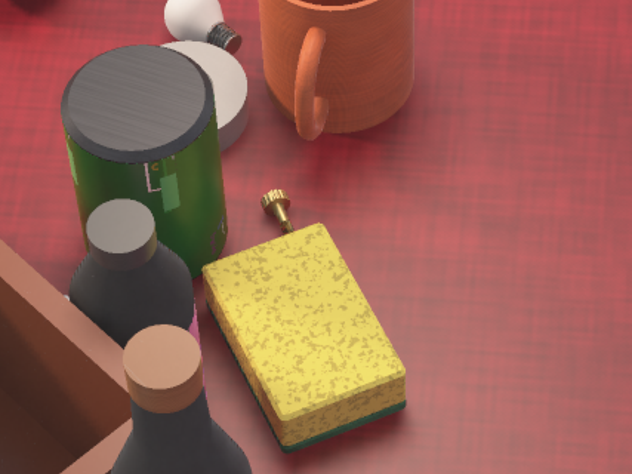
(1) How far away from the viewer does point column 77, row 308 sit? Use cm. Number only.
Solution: 110.9
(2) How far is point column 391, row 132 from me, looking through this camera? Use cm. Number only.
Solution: 131.9
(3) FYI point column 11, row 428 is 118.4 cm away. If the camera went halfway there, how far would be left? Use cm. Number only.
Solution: 59.2
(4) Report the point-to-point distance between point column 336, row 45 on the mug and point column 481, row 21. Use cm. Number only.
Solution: 12.6
